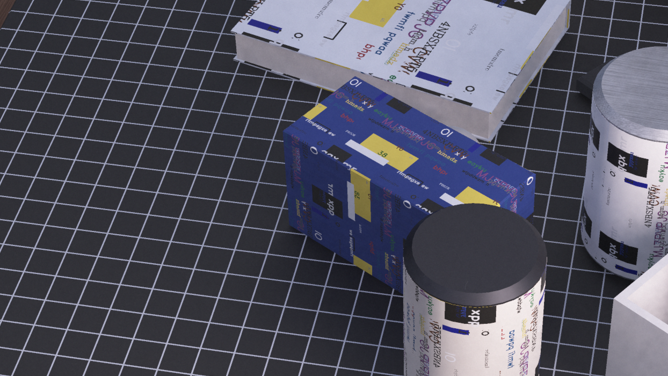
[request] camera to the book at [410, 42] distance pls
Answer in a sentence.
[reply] The depth of the book at [410, 42] is 110.8 centimeters.
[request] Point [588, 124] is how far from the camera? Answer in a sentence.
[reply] The depth of point [588, 124] is 108.4 centimeters.
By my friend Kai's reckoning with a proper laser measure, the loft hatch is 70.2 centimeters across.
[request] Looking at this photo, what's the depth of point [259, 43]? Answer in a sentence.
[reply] The z-distance from the camera to point [259, 43] is 111.8 centimeters.
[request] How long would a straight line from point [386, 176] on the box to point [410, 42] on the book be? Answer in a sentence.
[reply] The distance from point [386, 176] on the box to point [410, 42] on the book is 17.7 centimeters.
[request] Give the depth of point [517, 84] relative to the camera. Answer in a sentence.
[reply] The distance between the lens and point [517, 84] is 109.5 centimeters.
